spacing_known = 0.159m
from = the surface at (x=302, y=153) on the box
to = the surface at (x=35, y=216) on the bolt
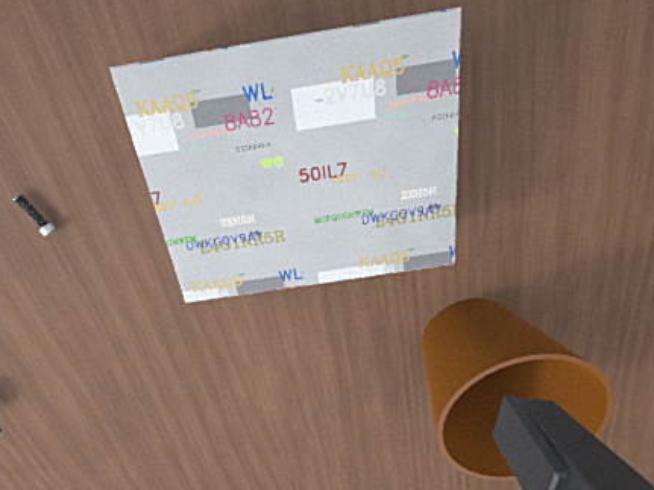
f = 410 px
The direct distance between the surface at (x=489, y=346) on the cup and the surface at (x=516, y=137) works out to 0.114m.
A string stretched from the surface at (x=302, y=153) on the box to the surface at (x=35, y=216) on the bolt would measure 0.159m.
